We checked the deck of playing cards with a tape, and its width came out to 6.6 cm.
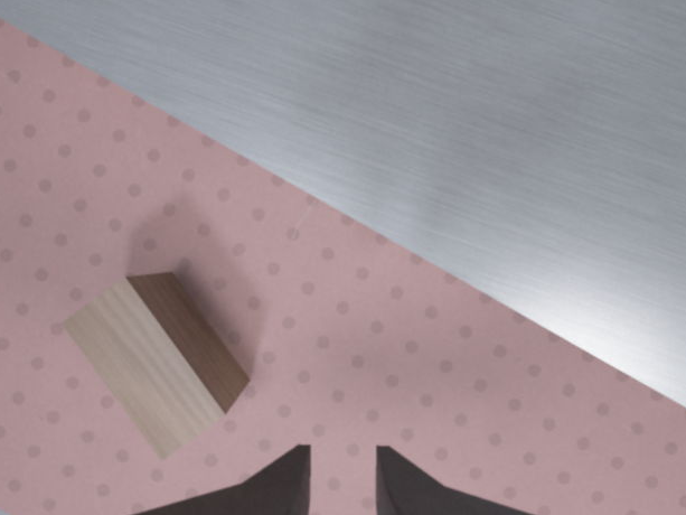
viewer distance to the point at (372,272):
20.5 cm.
